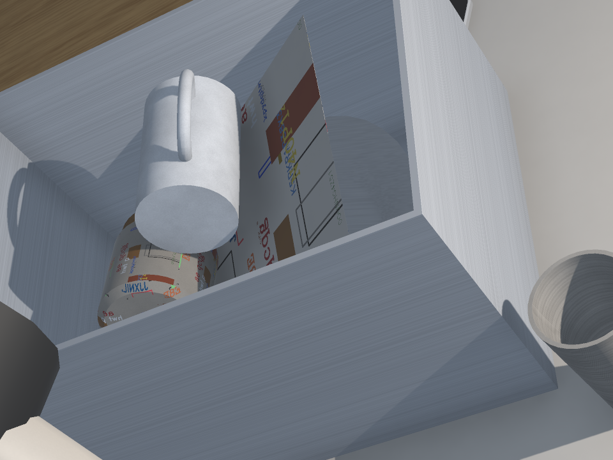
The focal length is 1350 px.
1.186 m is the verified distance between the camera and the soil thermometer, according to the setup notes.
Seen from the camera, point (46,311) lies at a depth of 1.133 m.
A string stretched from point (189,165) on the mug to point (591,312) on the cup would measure 0.3 m.
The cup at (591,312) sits 0.903 m from the camera.
